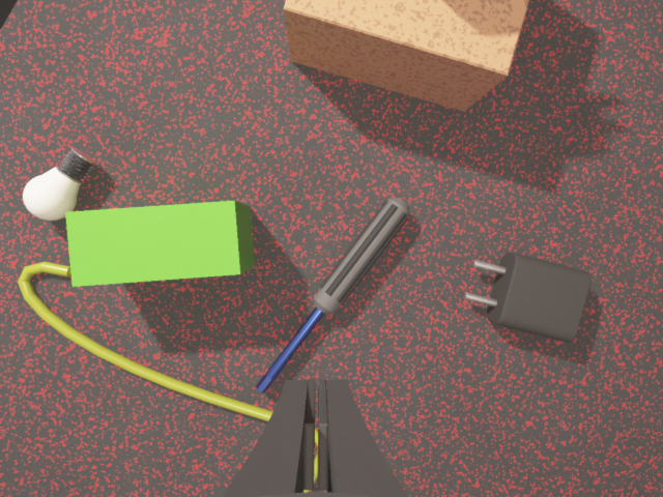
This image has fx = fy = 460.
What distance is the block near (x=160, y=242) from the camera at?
8.4 inches.
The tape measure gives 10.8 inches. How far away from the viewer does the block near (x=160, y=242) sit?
10.8 inches.
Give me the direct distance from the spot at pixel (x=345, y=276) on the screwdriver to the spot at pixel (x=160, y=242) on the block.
4.9 inches.
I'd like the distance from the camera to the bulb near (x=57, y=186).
12.1 inches.
